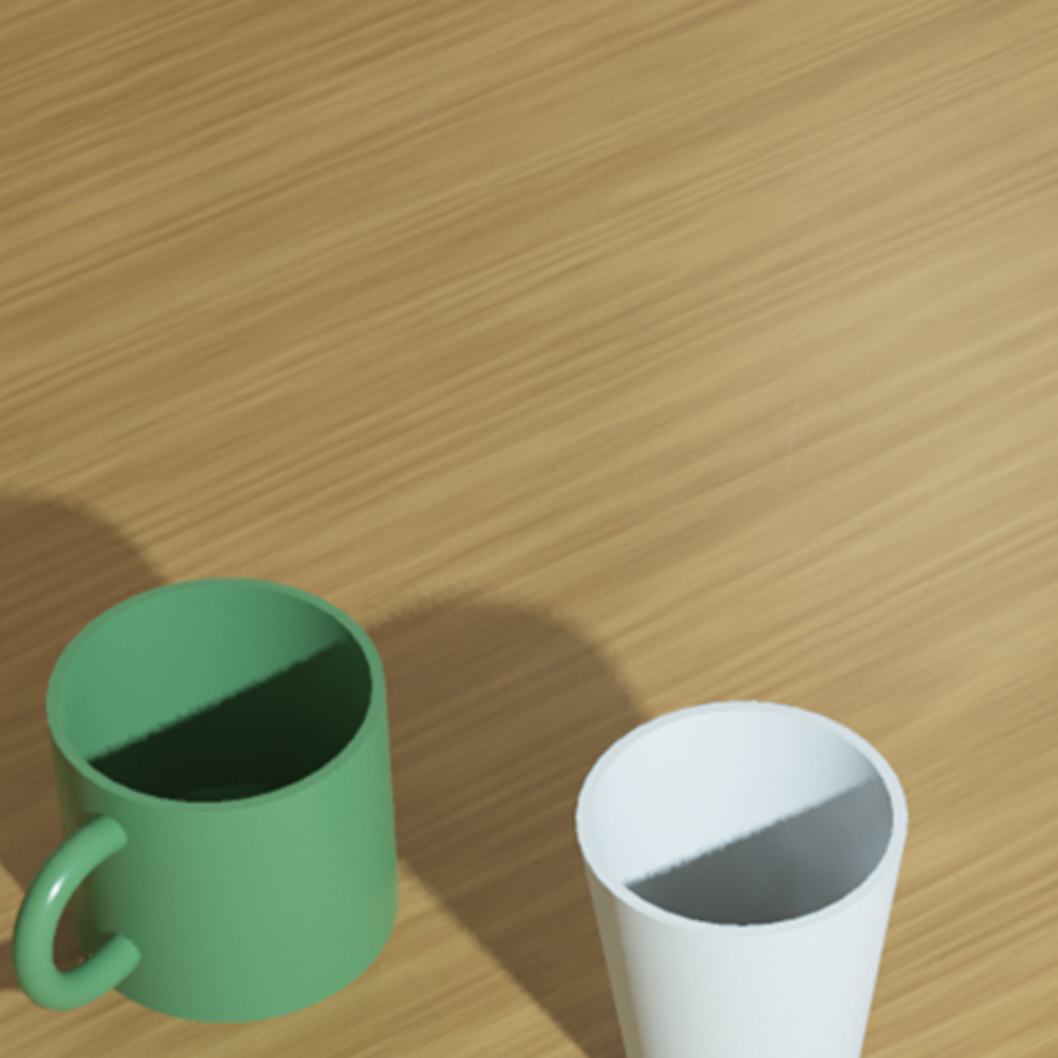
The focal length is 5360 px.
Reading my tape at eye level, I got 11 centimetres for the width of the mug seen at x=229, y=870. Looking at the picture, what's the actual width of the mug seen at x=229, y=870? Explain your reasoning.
Real span ≈ 11.0 cm (given)
There's nothing to calculate: the width is 11.0 cm.
